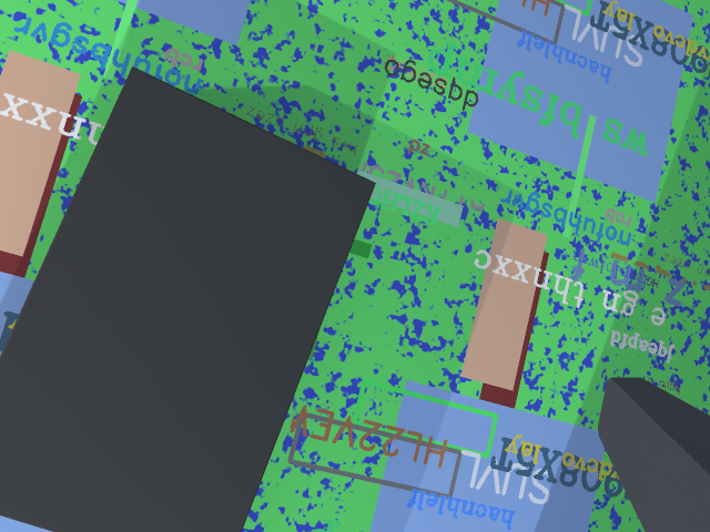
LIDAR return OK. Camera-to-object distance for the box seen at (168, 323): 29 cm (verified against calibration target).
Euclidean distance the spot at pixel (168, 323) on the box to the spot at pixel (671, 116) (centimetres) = 31.5
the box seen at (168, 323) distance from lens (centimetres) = 29
